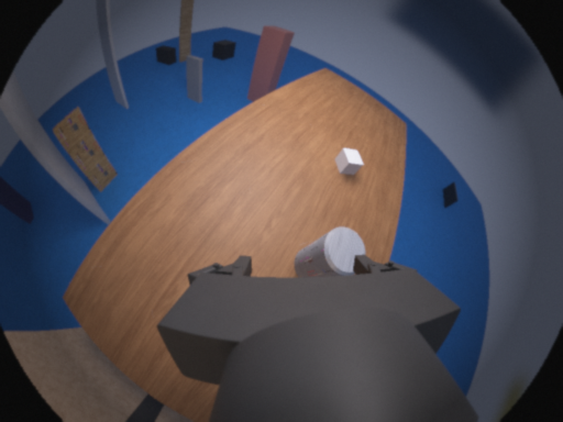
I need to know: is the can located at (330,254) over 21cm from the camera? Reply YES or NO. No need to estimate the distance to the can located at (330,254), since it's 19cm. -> NO
